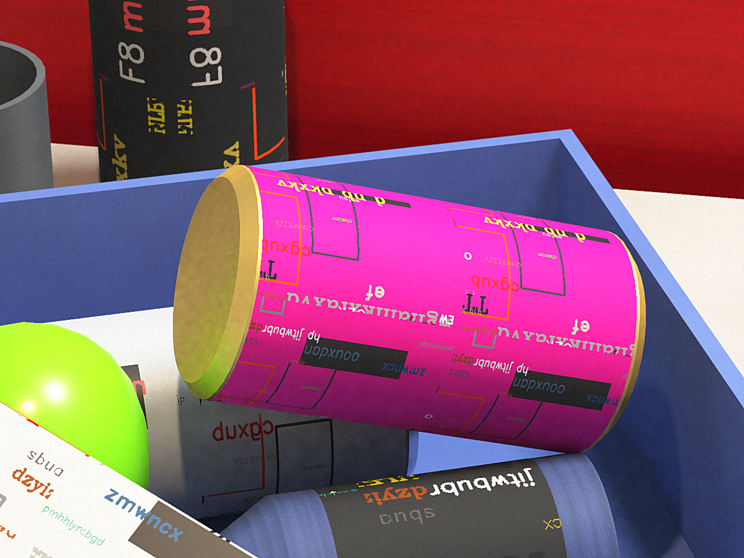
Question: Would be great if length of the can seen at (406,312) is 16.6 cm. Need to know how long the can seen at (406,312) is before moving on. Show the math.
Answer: Distance from the camera: about 72.6 cm
Opposite edges: (177, 274), (641, 358)
Size in the image = sqrt((641 - 177)^2 + (358 - 274)^2) = 472 px
Focal length: about 2560 px
Physical size = distance from the camera * size in the image / focal length = 72.6 * 472 / 2560 = 13.4 cm
